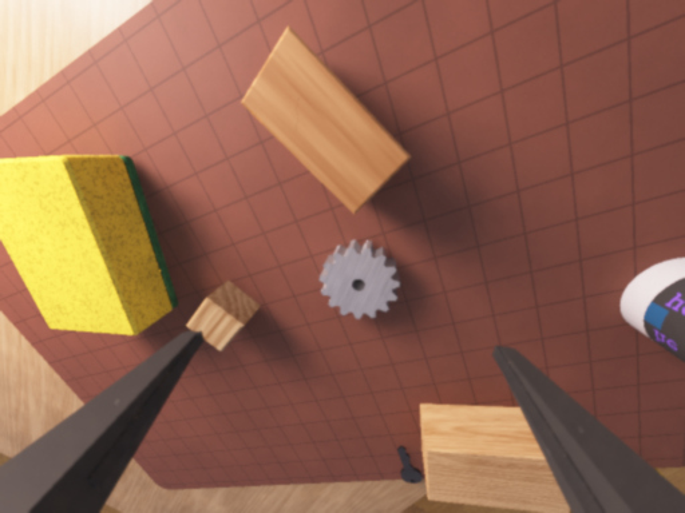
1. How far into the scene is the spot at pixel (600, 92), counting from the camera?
12 centimeters
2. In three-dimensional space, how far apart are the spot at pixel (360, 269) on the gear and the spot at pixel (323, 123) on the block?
8.2 centimeters
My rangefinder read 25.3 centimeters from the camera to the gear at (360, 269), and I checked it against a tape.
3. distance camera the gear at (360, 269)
25.3 centimeters
